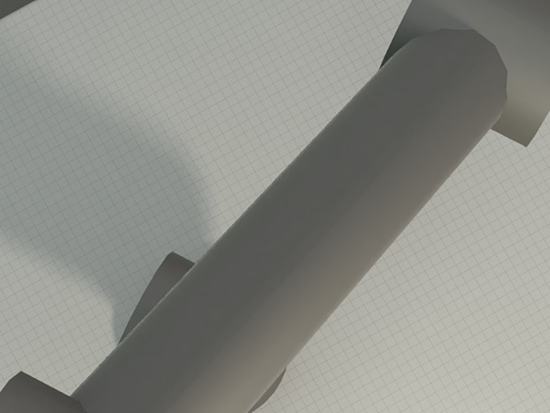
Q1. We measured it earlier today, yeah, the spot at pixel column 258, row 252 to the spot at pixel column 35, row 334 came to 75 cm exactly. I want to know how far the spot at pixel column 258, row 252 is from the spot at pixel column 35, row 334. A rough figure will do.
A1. 75 cm

